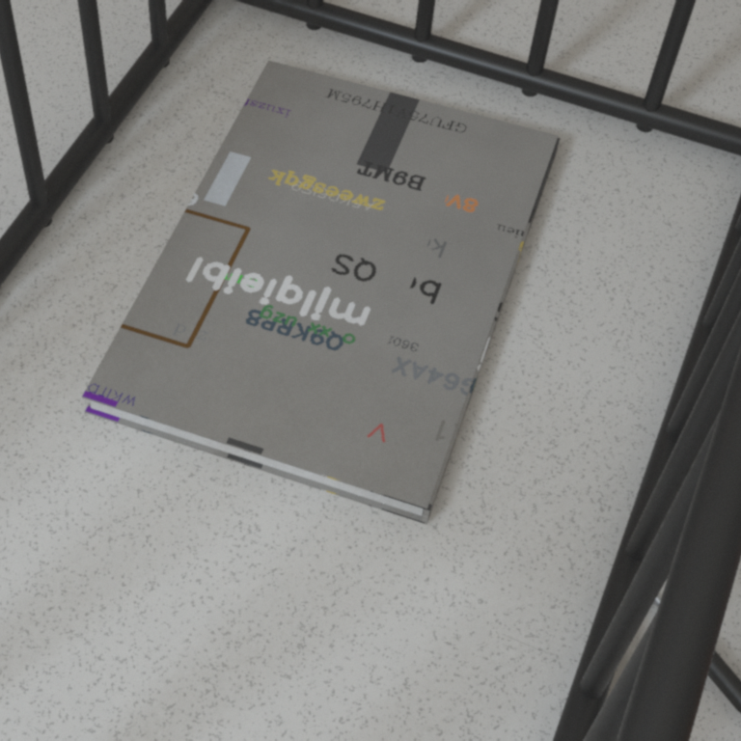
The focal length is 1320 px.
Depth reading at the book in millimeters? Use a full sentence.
The depth of the book is 484 mm.

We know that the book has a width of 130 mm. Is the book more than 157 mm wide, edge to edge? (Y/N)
N

